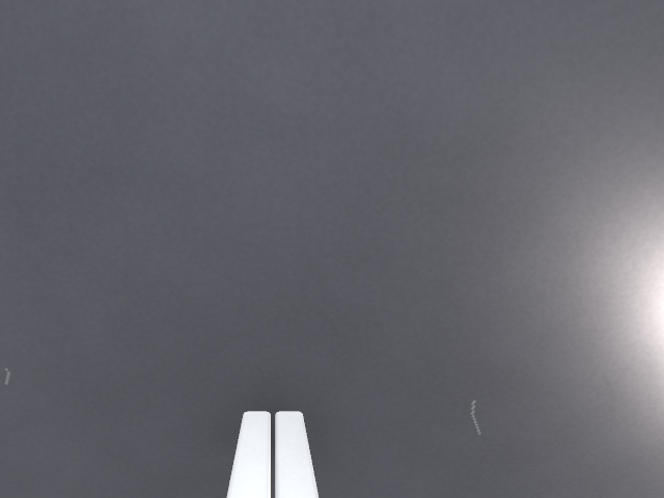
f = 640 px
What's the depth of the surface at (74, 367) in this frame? about 105mm
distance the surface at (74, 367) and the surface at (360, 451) about 53mm
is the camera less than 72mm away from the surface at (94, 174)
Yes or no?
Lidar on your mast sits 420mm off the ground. no
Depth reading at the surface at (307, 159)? about 90mm
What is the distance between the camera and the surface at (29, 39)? about 80mm
